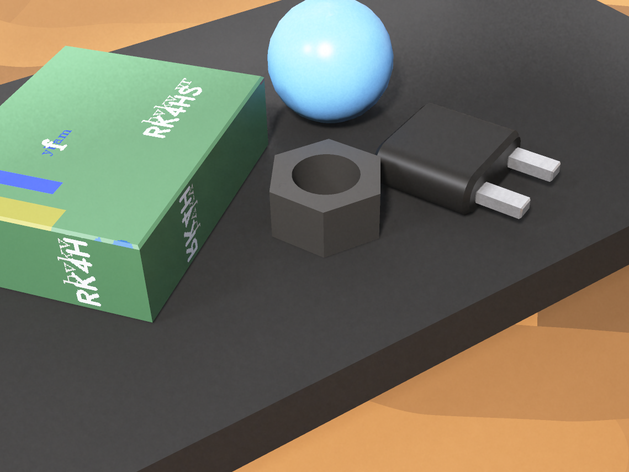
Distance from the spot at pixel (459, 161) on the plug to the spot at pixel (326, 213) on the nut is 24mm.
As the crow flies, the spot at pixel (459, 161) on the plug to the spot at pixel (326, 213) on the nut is 24mm.
